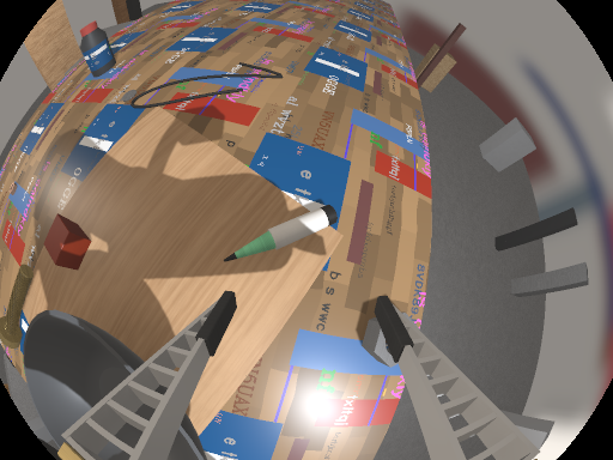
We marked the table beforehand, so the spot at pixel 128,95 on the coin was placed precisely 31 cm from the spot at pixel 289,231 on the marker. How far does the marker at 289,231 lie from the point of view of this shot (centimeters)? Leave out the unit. 16.4
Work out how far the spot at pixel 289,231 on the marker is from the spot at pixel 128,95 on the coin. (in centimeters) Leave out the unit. 31
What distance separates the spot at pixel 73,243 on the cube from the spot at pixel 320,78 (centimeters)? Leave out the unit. 36.4
